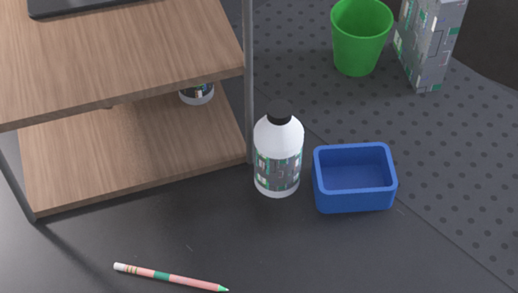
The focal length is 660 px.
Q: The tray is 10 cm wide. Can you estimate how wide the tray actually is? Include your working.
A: True size ≈ 10.0 cm, as given
Answer: 10.0 cm
